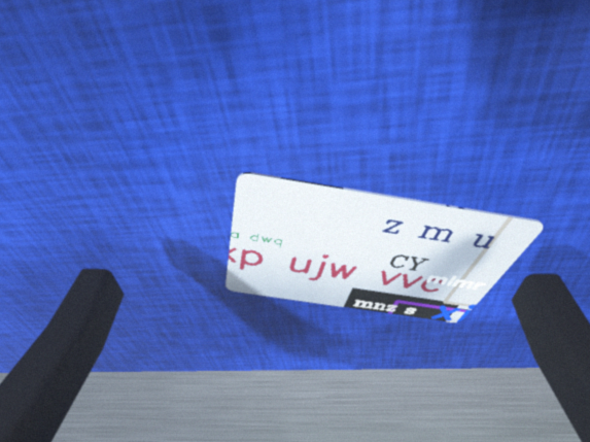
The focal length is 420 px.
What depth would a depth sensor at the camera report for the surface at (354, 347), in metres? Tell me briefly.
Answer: About 0.172 metres.
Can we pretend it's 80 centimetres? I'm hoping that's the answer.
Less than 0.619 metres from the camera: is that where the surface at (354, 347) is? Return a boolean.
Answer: true
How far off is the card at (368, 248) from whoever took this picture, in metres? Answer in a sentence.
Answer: It's roughly 0.127 metres from the lens.
